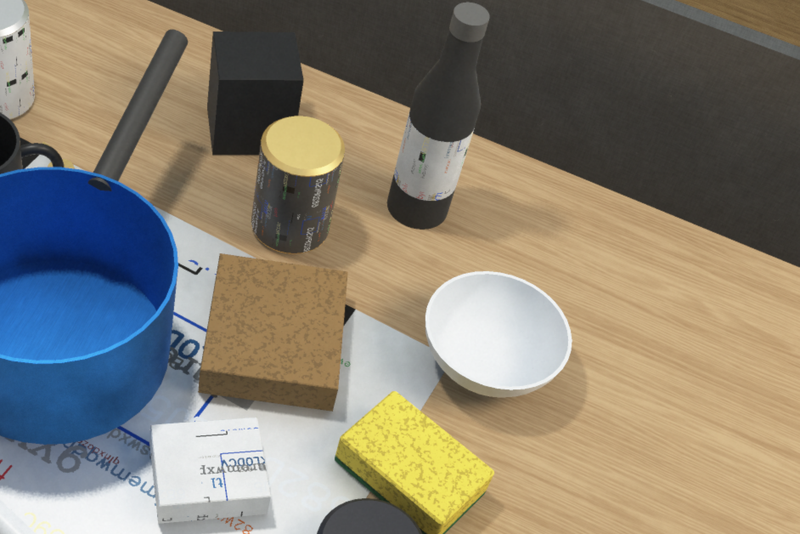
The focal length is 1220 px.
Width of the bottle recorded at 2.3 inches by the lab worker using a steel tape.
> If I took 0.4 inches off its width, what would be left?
It works out to 1.9 inches.
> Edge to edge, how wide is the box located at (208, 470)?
3.5 inches
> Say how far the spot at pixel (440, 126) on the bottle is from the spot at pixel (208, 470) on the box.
I get 14.5 inches.
